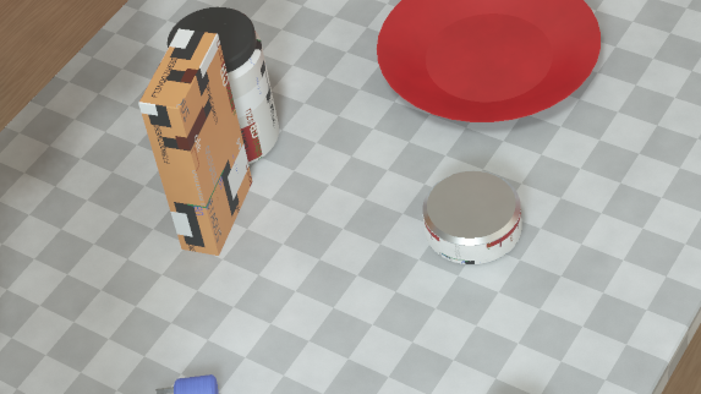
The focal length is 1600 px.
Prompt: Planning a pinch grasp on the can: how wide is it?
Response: 0.08 m

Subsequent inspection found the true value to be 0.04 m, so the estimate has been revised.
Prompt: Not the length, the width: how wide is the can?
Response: 0.04 m

